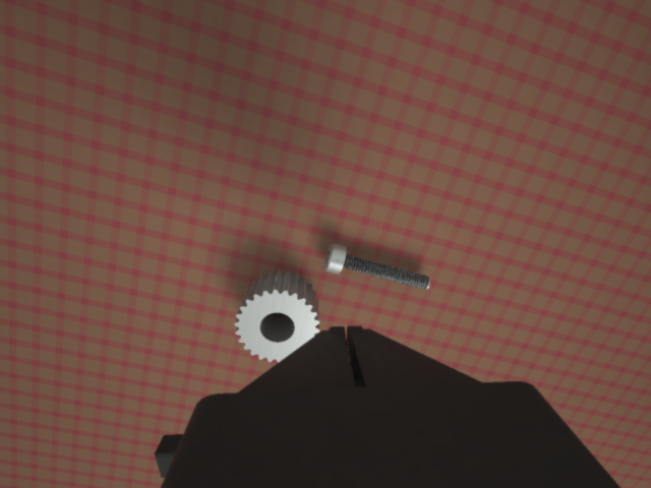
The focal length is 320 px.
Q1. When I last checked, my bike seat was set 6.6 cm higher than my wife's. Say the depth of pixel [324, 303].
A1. 18.1 cm

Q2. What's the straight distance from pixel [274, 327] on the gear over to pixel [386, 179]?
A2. 9.9 cm

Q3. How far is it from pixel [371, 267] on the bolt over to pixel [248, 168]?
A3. 8 cm

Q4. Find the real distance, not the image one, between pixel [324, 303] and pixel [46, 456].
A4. 21.5 cm

